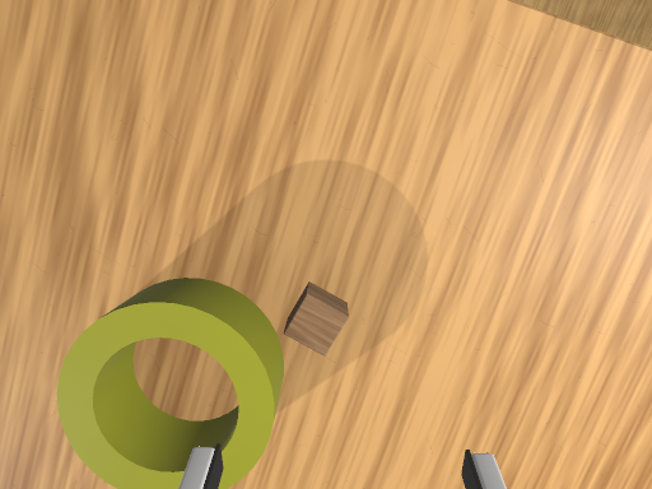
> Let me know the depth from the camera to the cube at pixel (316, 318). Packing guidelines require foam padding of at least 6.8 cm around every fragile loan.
24.4 cm
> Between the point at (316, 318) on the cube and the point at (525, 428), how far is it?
15.7 cm
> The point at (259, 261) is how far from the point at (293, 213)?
3.6 cm
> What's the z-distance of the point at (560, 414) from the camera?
28.1 cm
